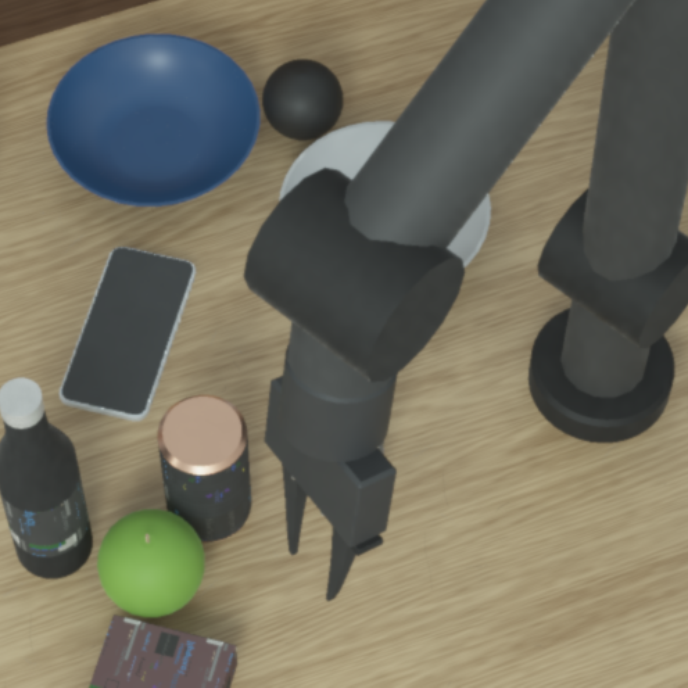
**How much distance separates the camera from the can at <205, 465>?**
about 1.6 metres

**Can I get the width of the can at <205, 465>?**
about 0.06 metres

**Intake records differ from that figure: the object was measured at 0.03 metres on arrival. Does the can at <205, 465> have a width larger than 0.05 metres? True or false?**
false

